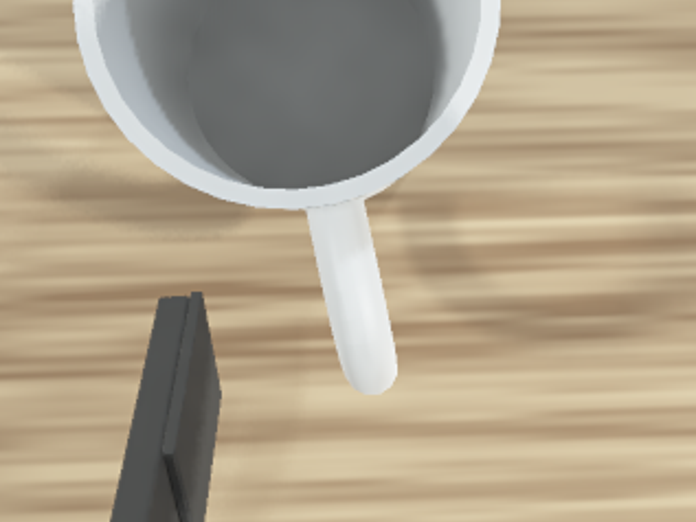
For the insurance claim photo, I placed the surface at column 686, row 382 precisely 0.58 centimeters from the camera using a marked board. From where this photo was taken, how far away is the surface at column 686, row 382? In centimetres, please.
That 0.58 centimeters doesn't fit this picture. I'd estimate 25.8 centimeters.
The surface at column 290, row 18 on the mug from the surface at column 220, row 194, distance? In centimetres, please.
10.3 centimeters
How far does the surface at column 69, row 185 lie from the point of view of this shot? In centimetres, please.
25.6 centimeters
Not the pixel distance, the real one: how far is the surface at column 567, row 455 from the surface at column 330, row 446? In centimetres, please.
5.8 centimeters
